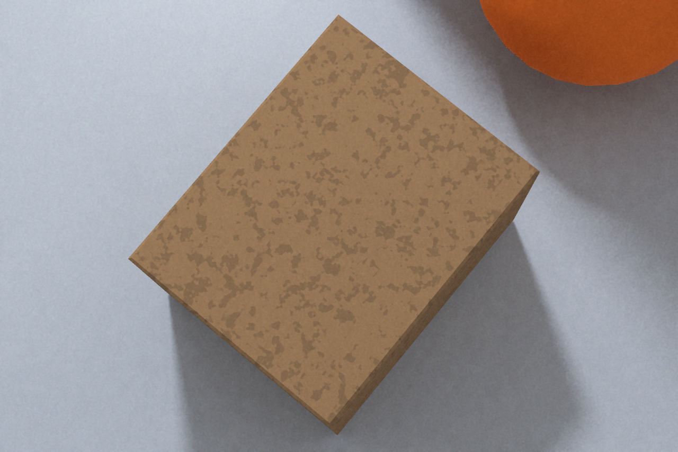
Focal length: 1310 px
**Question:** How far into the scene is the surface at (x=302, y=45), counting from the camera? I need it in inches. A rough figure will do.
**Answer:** 17 inches.

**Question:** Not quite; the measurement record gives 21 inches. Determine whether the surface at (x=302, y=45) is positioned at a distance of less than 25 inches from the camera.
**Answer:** Yes.

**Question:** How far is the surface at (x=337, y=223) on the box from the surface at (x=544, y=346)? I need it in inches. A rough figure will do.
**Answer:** 5 inches.

